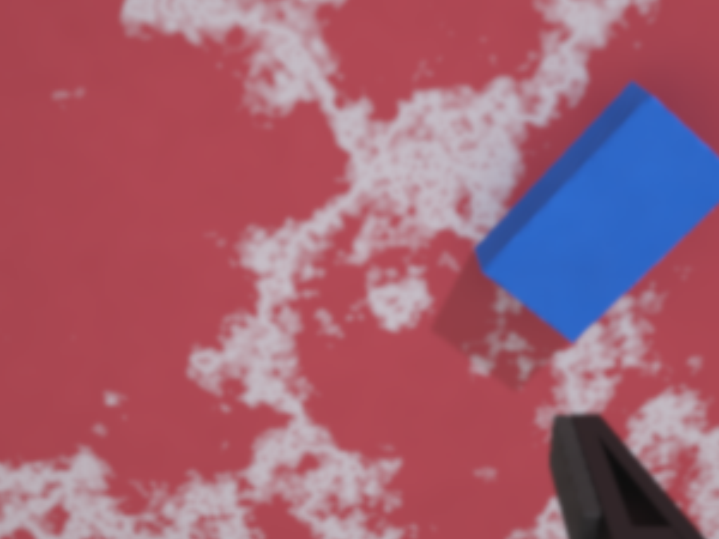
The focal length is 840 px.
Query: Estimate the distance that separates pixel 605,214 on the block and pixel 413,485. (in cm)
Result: 13.8 cm
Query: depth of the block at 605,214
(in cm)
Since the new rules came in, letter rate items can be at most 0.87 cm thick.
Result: 26.4 cm
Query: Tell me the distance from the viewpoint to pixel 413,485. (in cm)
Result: 33.5 cm
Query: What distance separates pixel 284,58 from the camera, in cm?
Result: 26.8 cm
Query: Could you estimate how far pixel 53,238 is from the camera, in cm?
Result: 29.5 cm
